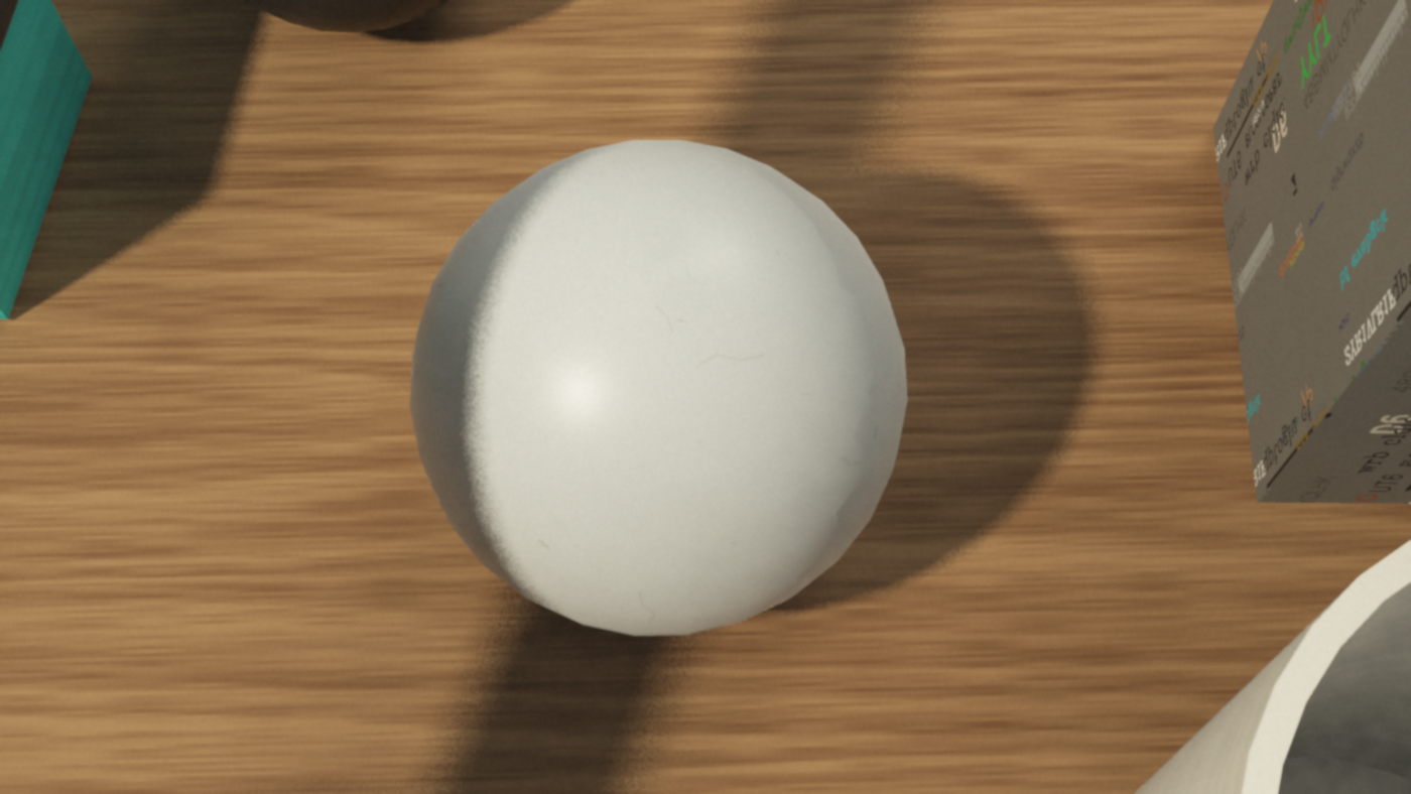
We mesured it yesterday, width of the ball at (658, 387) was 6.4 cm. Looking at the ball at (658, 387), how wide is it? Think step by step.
True span = 6.4 cm (from the question)
There's nothing to calculate: the width is 6.4 cm.
